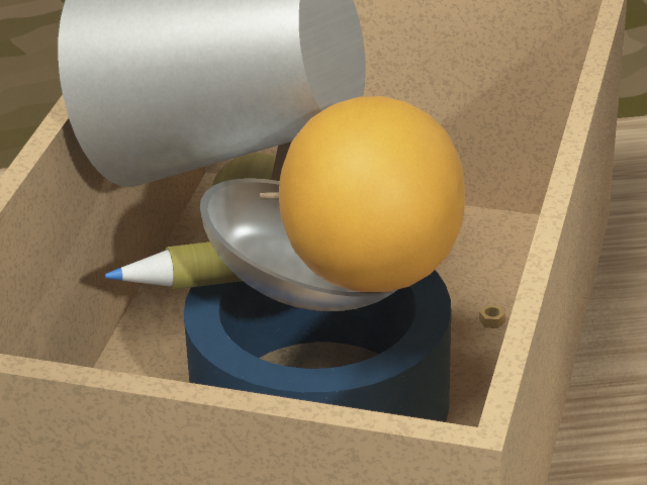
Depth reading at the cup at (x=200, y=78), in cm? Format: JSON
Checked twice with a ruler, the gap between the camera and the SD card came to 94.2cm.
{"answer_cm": 64.2}
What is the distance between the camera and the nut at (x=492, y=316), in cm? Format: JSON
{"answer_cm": 75.2}
